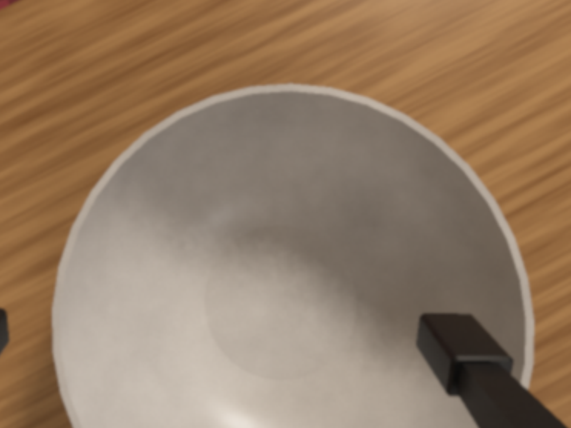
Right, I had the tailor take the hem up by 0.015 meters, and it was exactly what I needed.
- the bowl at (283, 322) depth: 0.259 meters.
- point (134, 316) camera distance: 0.236 meters.
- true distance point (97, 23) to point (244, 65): 0.084 meters.
